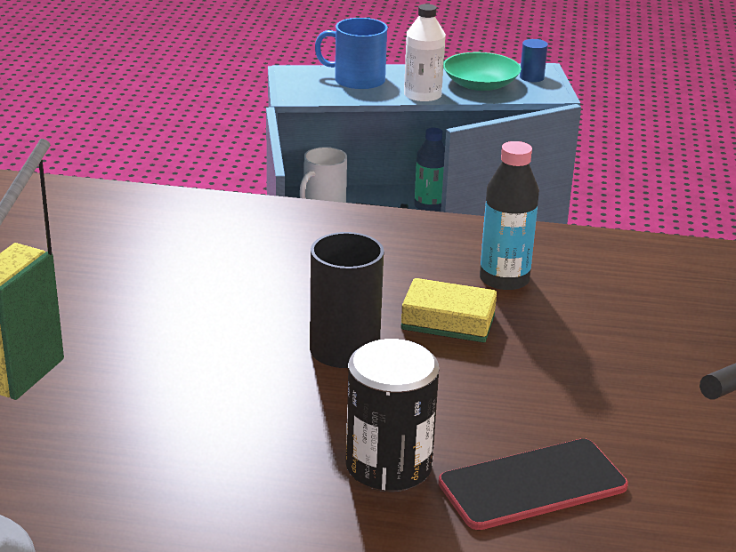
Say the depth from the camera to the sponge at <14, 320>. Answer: ~42.1 inches.
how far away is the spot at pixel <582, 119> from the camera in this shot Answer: ~161.8 inches.
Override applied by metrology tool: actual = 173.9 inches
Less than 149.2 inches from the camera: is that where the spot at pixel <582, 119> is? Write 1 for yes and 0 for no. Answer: 0
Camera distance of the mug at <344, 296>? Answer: ~54.2 inches.
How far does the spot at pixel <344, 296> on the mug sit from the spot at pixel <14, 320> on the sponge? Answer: ~13.9 inches.
